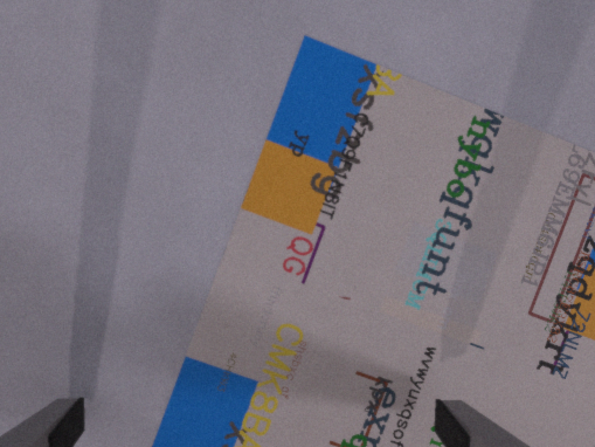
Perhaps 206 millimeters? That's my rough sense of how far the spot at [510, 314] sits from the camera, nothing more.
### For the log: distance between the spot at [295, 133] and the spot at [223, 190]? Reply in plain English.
Taking depth into account, the spot at [295, 133] and the spot at [223, 190] are 26 millimeters apart.

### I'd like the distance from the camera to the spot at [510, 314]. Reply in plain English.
In camera coordinates, the spot at [510, 314] has a depth of 153 millimeters.

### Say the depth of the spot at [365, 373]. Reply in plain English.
The camera is separated from the spot at [365, 373] by 149 millimeters.

